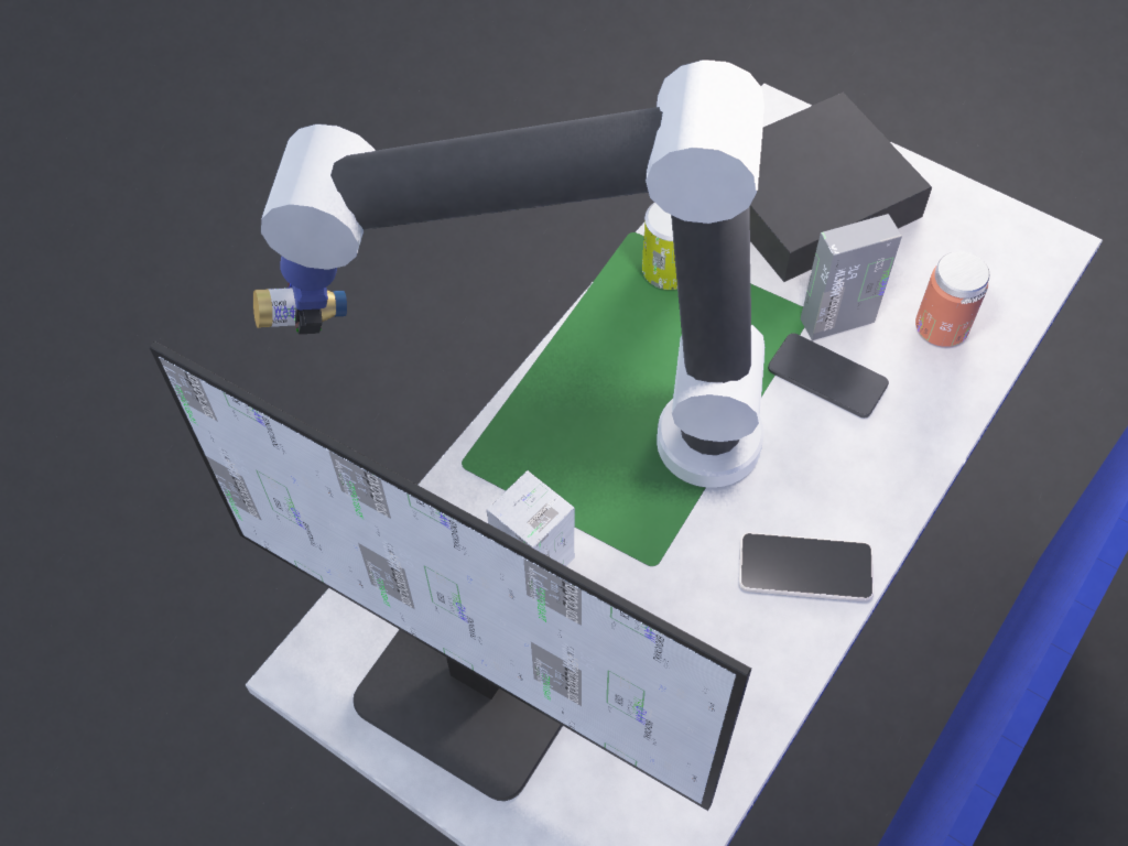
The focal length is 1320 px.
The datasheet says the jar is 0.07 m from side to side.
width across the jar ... 0.07 m
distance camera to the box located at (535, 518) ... 1.47 m
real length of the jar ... 0.13 m
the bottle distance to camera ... 1.51 m
